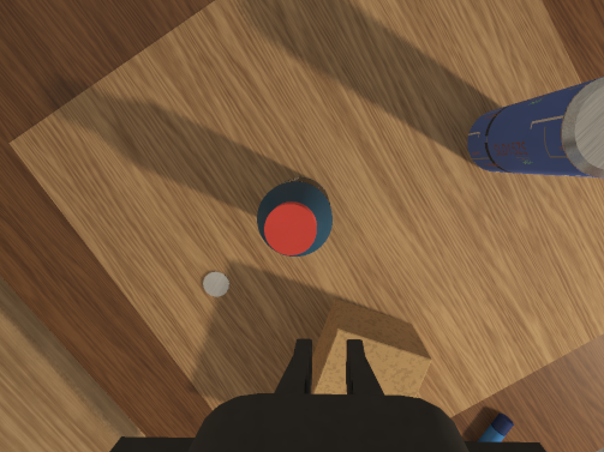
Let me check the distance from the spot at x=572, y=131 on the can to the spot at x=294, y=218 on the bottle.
approximately 154 mm
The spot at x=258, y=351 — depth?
approximately 355 mm
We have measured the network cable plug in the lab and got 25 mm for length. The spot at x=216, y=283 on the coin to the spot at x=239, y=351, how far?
approximately 72 mm
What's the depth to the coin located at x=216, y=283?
approximately 343 mm
